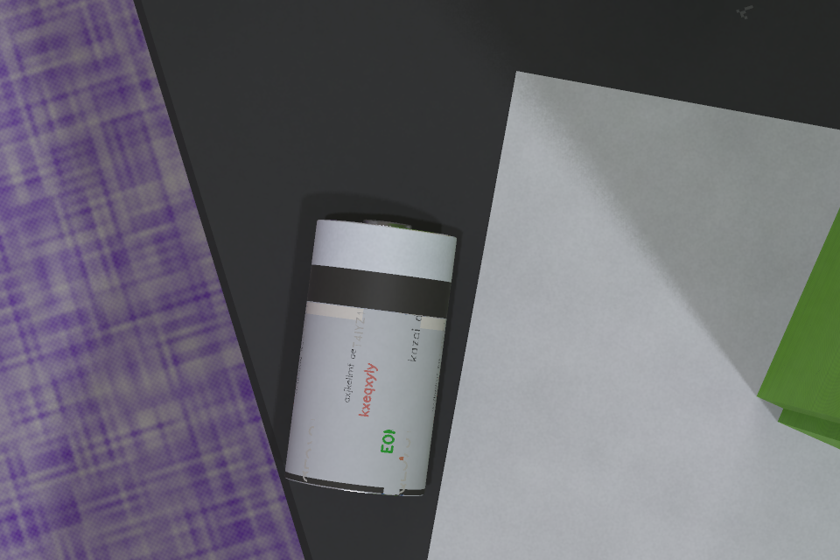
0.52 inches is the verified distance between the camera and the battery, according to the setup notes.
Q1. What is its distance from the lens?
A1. About 22 inches, going by the photo. Is 0.52 inches a typo?

